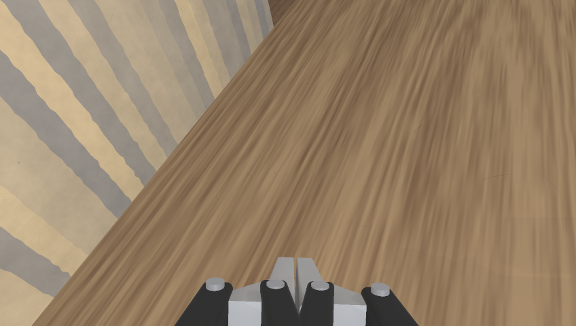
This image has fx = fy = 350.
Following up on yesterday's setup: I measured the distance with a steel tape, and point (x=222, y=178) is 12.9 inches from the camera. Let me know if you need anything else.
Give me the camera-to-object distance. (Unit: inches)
12.9 inches
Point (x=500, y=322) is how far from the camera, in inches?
8.3 inches
